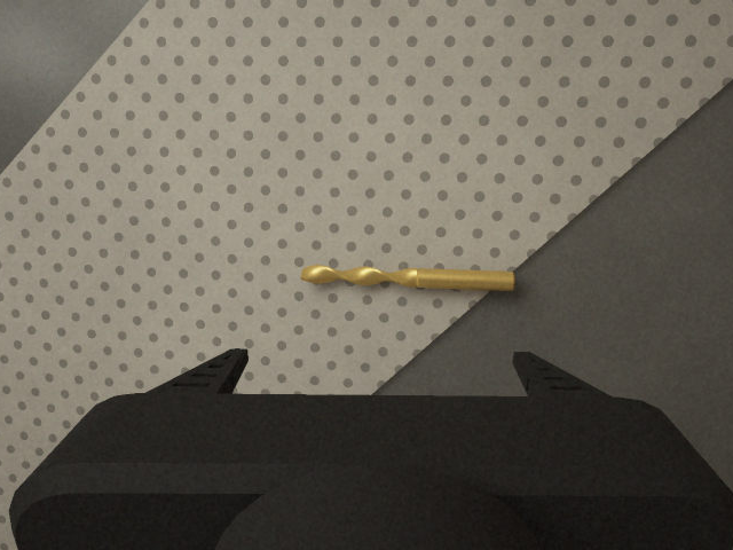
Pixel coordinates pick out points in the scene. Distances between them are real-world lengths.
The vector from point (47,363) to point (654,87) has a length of 32.3 centimeters.
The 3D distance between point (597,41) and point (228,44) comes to 16.4 centimeters.
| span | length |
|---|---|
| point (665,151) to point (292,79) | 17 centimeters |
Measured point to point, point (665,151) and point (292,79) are 17 centimeters apart.
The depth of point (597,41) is 19.7 centimeters.
